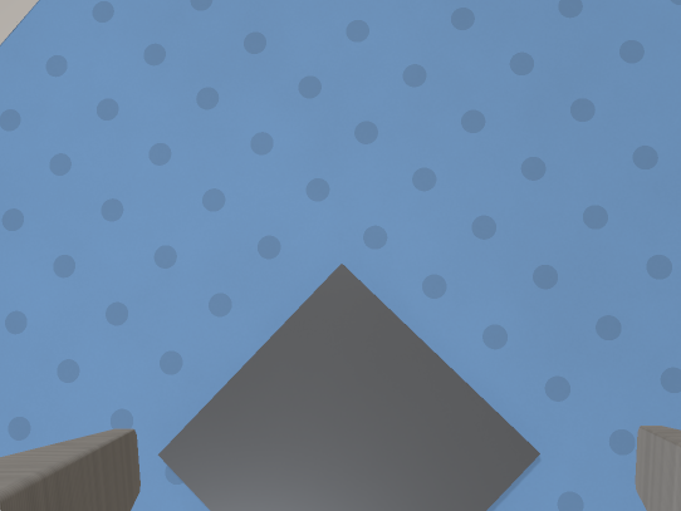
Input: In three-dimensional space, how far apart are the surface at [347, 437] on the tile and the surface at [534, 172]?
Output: ~10.2 centimeters
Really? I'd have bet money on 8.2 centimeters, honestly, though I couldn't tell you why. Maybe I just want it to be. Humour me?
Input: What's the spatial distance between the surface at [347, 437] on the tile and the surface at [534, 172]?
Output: ~10.2 centimeters
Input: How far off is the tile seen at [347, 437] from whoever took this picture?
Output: ~20.7 centimeters
